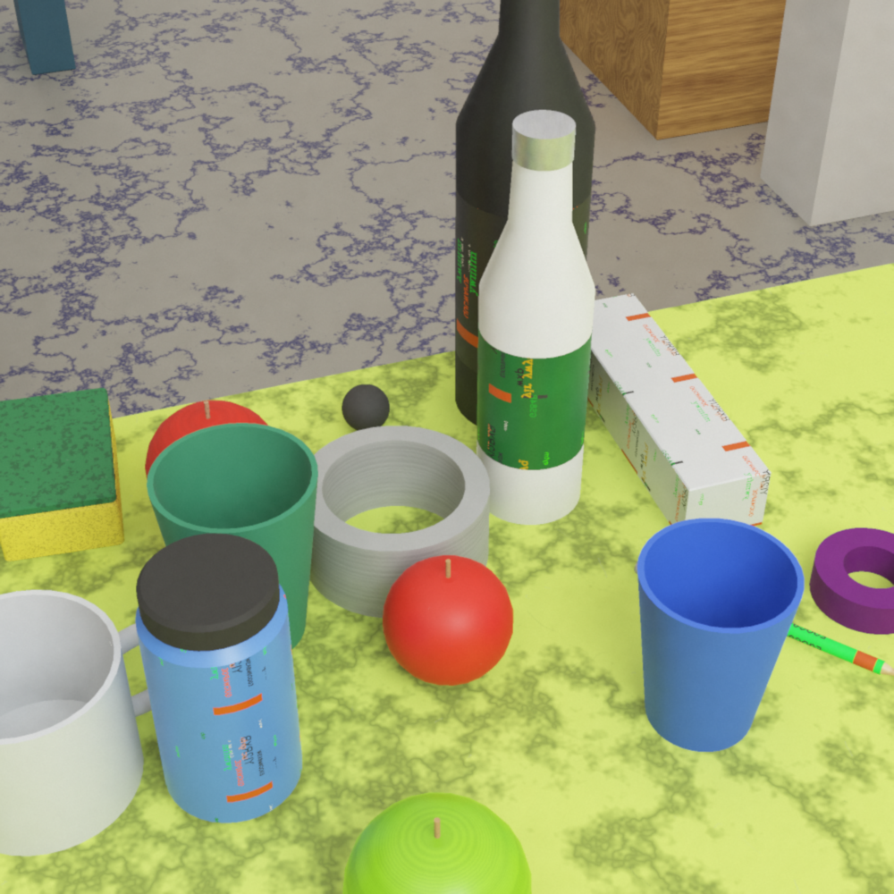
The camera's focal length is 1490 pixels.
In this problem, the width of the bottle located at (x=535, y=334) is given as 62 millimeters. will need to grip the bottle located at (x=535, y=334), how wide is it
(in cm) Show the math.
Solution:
Real size ≈ 6.2 cm (as stated)
So the width is 6.2 cm.
